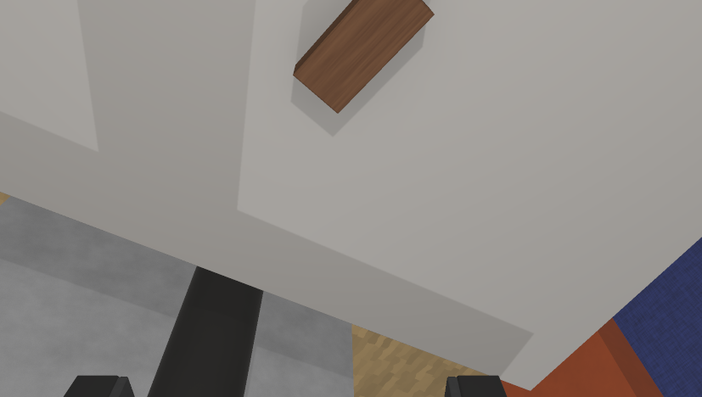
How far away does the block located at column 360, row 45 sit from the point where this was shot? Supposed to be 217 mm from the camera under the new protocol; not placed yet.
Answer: Depth: 245 mm.
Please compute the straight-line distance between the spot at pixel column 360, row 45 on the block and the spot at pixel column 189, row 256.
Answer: Approximately 187 mm.
